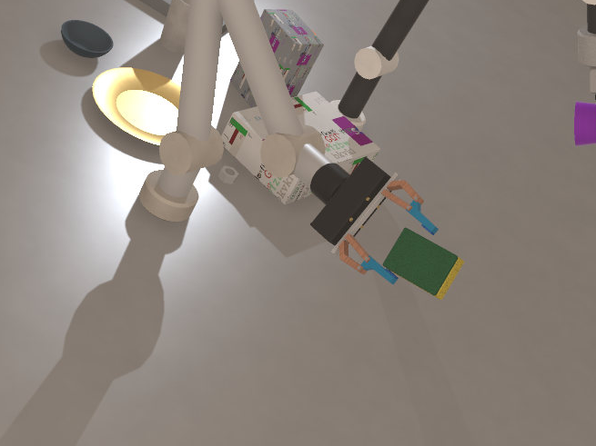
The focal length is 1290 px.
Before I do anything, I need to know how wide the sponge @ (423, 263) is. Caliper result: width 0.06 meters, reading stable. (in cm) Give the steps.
Physical size ≈ 6.0 cm, as given
There's nothing to calculate: the width is 6.0 cm.
